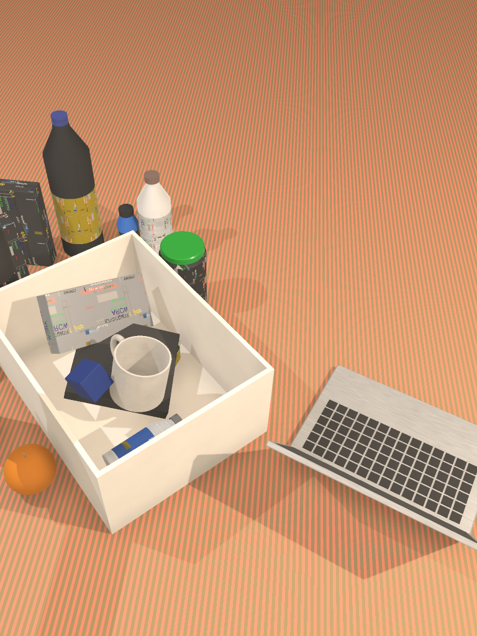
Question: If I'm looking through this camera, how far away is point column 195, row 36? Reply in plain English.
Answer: It's roughly 2.105 m from the lens.

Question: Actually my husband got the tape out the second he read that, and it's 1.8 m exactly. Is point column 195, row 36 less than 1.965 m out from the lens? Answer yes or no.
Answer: yes

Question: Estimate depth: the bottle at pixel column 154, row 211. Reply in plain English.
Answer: The camera is 1.067 m from the bottle at pixel column 154, row 211.

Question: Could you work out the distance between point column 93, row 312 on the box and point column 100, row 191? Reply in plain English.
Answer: Straight line: 0.463 m.

